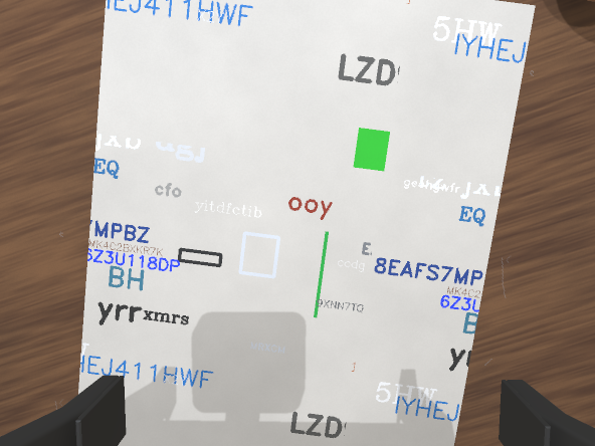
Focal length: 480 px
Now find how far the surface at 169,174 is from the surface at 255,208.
1.9 inches
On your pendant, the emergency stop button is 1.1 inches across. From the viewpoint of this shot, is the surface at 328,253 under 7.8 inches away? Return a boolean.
False
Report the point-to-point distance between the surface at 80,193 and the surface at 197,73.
3.4 inches
